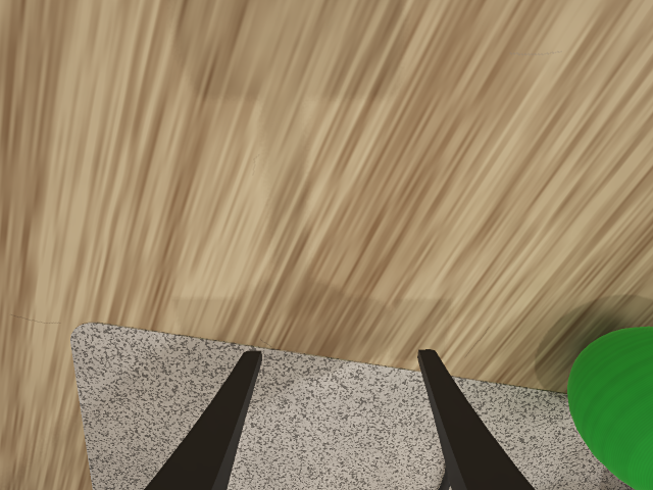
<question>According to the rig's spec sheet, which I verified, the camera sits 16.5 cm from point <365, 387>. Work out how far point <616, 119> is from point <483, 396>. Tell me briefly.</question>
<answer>13.4 cm</answer>
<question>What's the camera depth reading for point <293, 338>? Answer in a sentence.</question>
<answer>It's 15.6 cm away.</answer>
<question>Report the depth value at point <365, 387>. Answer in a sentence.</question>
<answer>The answer is 16.5 cm.</answer>
